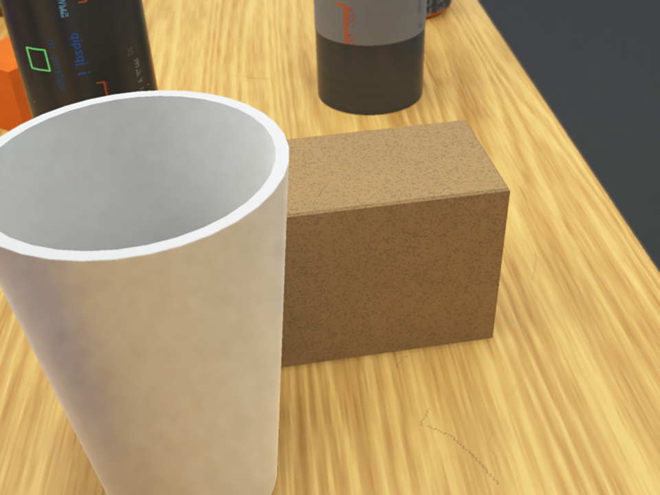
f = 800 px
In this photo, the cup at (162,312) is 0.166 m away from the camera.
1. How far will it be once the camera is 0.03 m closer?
0.136 m
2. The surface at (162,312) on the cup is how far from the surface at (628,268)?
0.222 m
